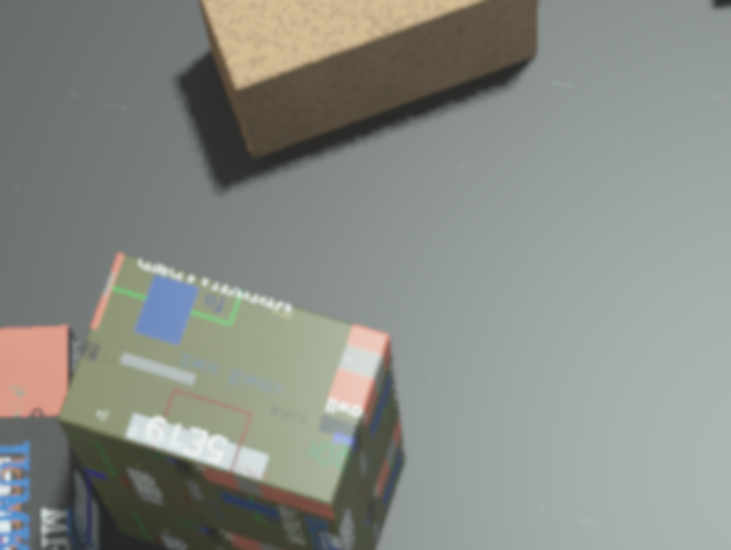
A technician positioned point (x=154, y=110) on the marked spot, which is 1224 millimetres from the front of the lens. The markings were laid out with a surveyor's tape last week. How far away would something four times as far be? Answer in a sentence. Going by the figure you gave, it's 4896 millimetres.
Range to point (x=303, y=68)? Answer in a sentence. That's 1144 millimetres.
